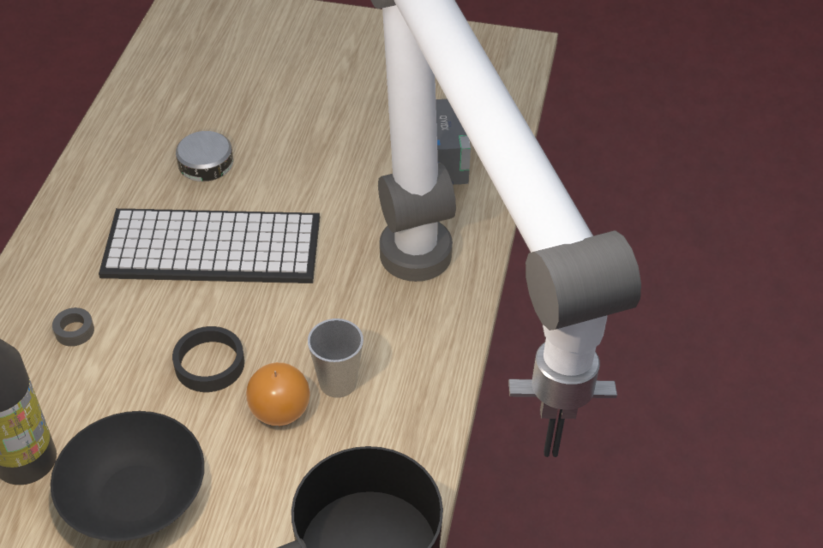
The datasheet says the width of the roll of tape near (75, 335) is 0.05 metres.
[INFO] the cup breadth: 0.06 metres
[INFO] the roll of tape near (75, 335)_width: 0.05 metres
